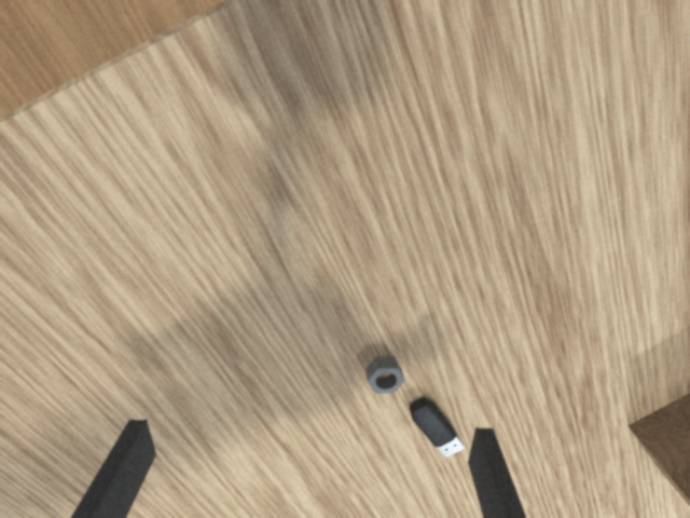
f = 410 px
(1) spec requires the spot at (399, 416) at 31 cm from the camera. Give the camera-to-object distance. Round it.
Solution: 22 cm
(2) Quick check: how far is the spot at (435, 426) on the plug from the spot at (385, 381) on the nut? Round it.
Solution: 4 cm
